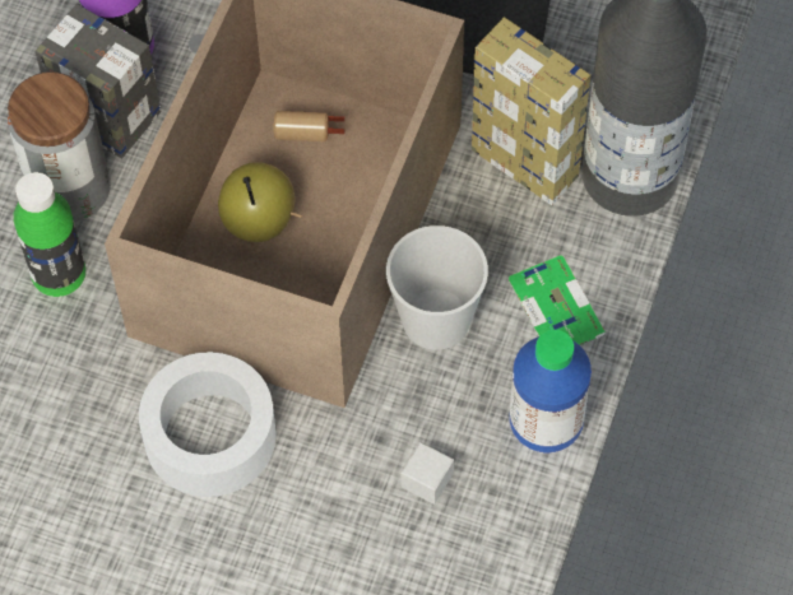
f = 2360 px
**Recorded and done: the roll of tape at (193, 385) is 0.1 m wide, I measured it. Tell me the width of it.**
0.1 m

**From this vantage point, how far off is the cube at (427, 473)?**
1.8 m

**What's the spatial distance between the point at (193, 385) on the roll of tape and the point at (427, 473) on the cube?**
0.2 m

